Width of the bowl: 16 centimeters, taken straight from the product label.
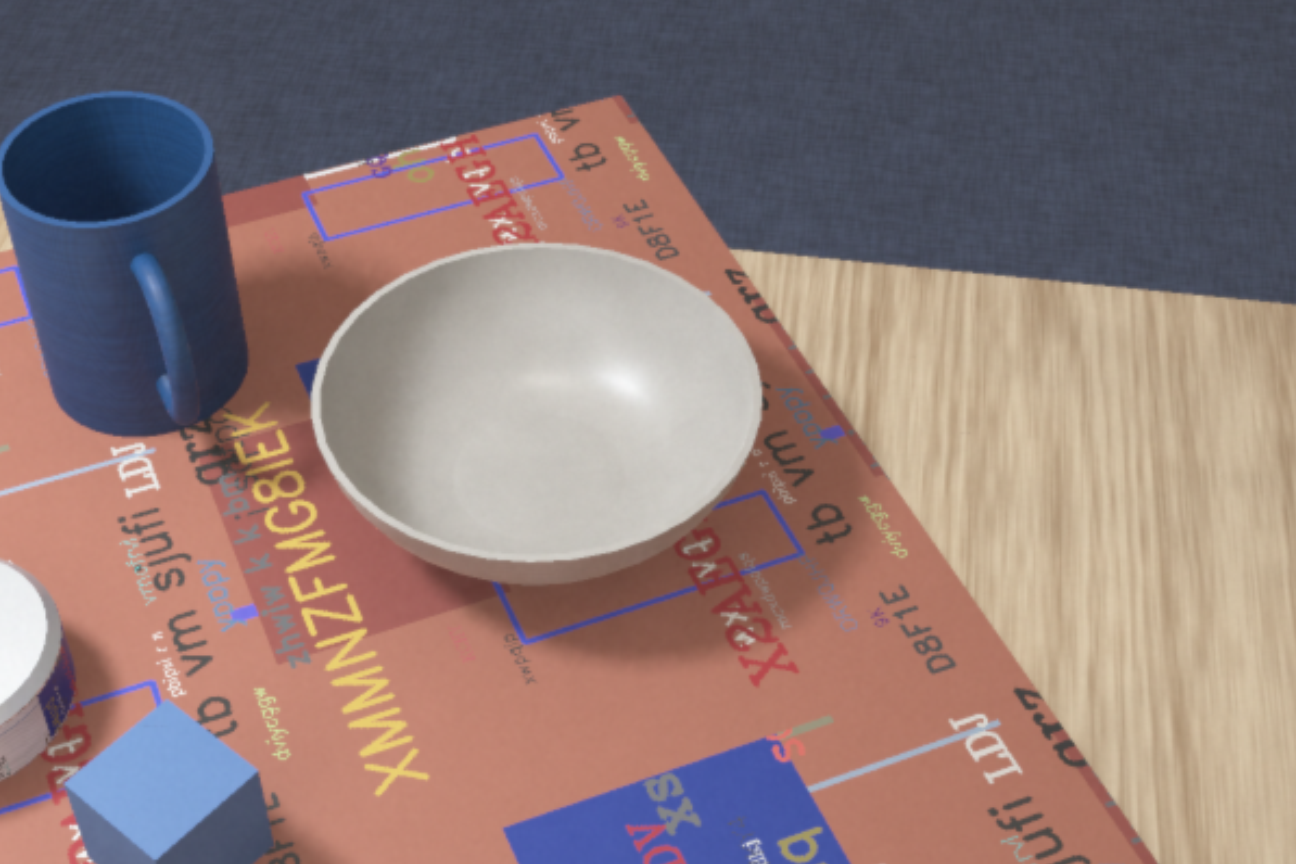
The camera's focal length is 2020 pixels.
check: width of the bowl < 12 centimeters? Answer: no
